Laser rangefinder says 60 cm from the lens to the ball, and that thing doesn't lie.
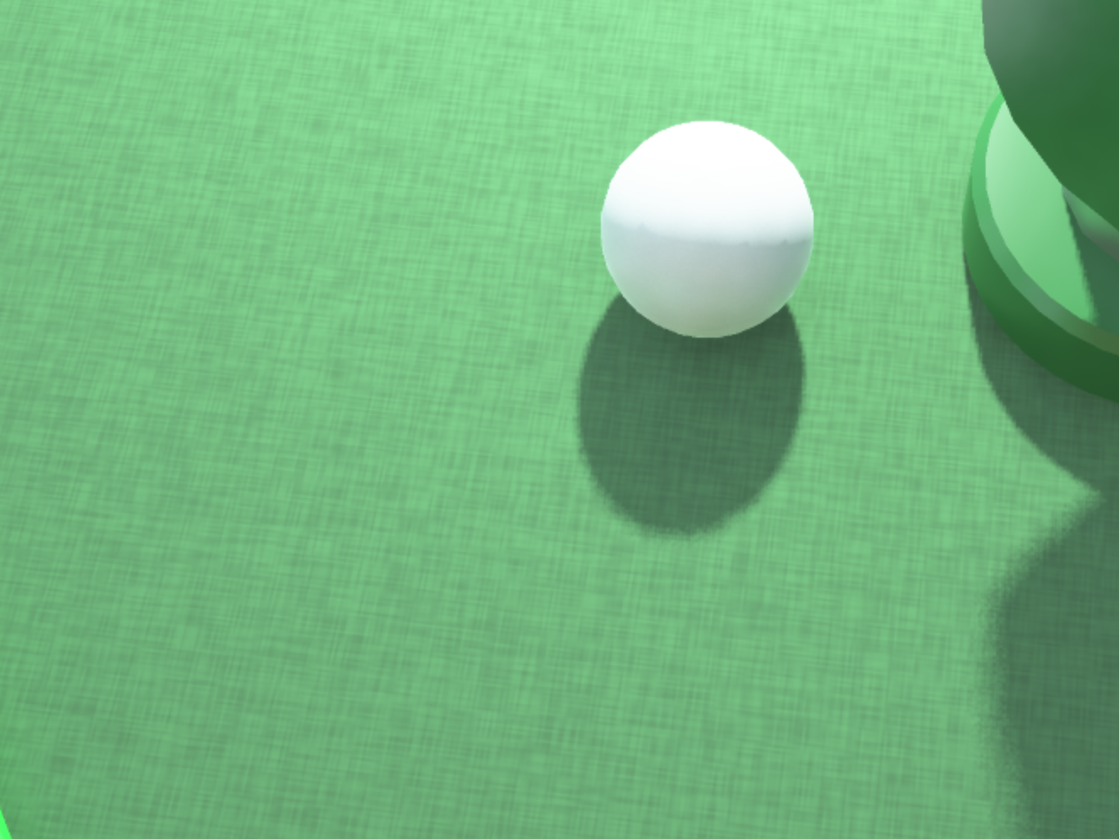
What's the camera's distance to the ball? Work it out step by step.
Distance = 60.0 cm, as given
Answer: 60.0 cm
